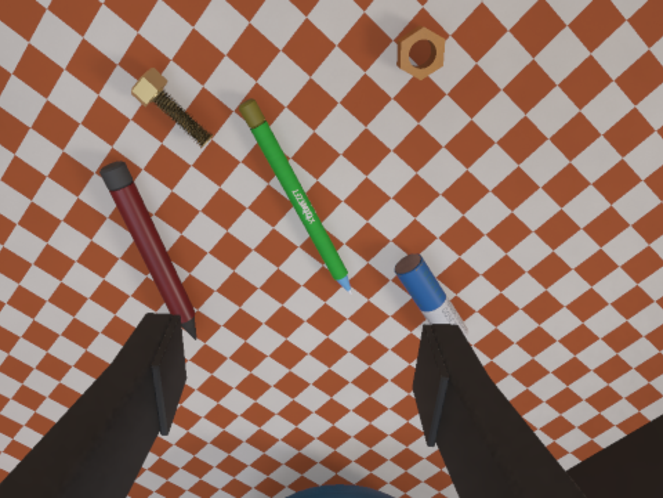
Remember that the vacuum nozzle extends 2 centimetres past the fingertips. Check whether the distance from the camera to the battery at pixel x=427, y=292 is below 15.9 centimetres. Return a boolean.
false
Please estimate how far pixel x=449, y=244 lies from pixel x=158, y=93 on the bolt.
approx. 14.3 centimetres
